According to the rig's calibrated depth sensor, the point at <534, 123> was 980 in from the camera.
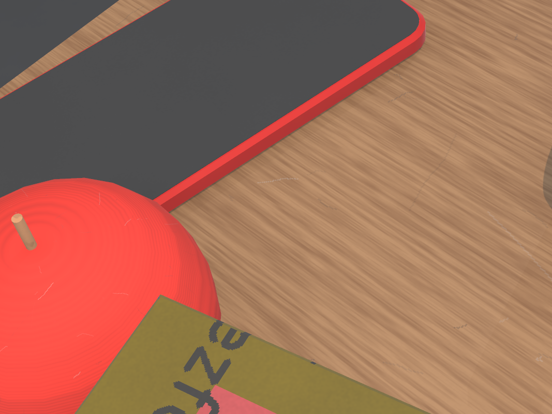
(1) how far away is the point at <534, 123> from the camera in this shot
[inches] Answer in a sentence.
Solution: That 980 in doesn't fit this picture. I'd estimate 12.9 in.
